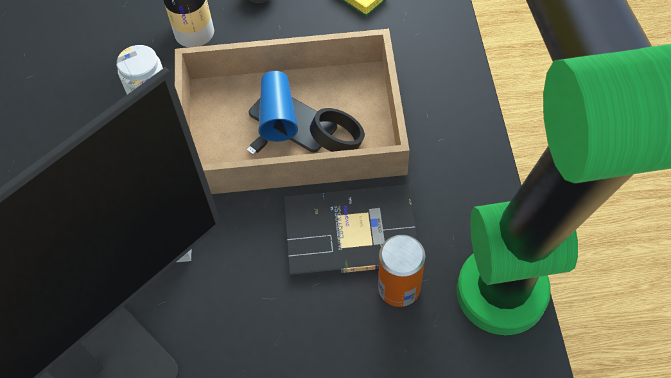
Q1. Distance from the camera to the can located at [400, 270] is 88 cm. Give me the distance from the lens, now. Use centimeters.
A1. 88 cm

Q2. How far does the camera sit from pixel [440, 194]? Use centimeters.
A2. 104 cm

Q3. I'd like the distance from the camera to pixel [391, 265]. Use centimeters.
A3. 88.4 cm

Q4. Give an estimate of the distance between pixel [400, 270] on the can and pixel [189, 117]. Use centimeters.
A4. 40.8 cm

